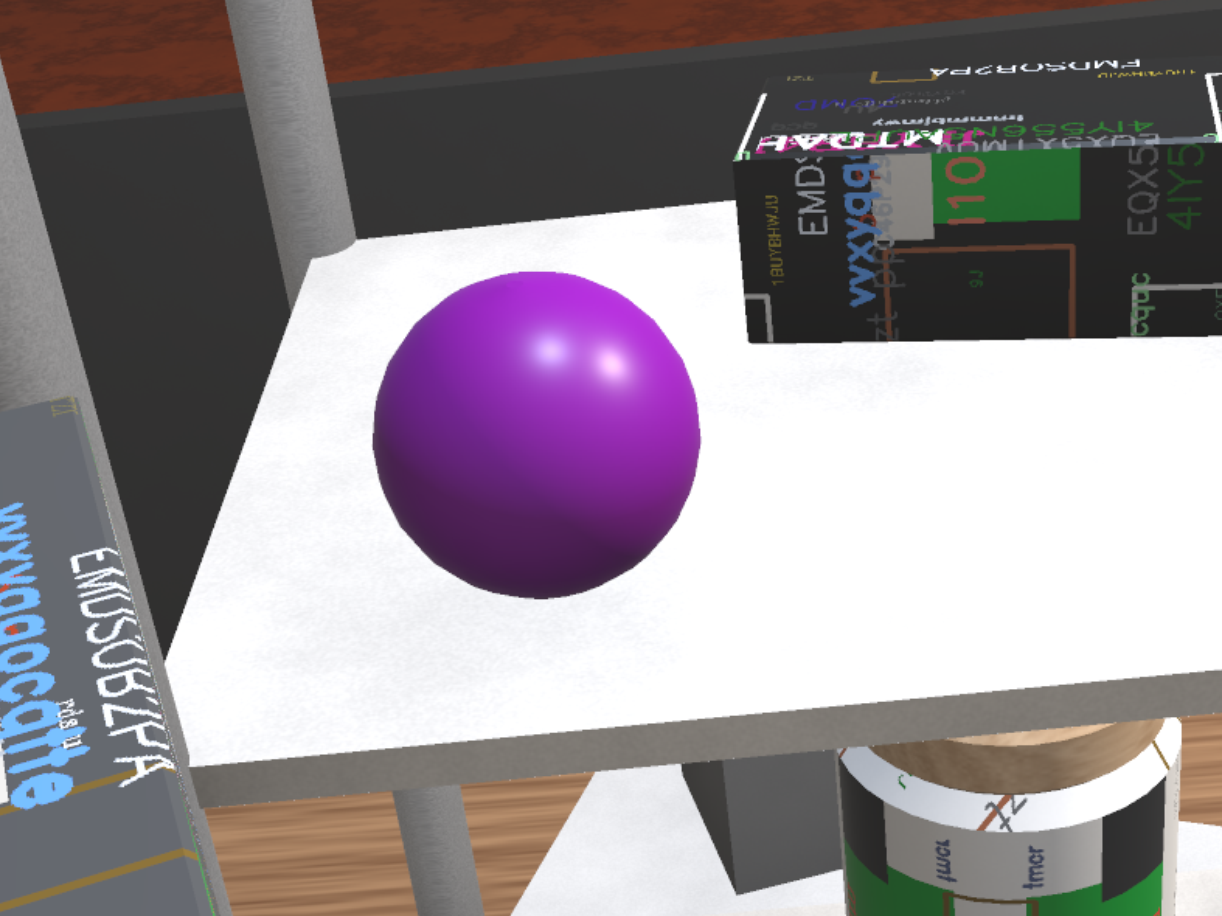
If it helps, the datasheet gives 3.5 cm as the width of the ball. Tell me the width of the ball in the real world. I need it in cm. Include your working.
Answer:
Actual size = 3.5 cm, as given
Answer: 3.5 cm
